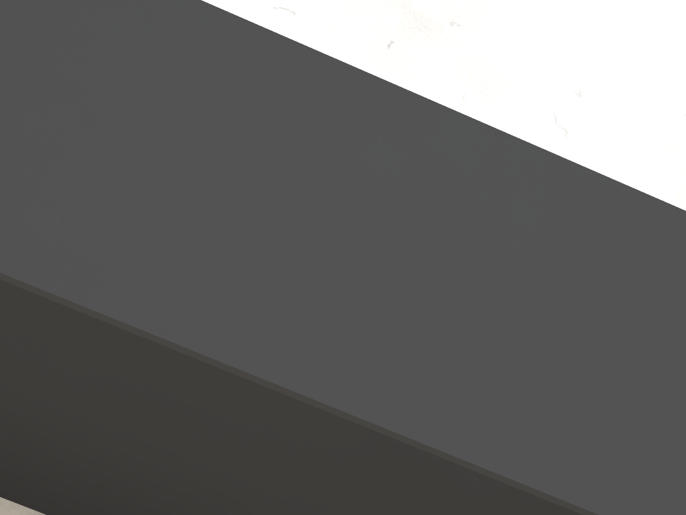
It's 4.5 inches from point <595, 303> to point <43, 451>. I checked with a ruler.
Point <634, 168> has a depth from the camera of 22.2 inches.
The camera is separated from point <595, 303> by 17 inches.
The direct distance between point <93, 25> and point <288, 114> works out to 1.7 inches.
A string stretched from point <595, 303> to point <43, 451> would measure 4.5 inches.
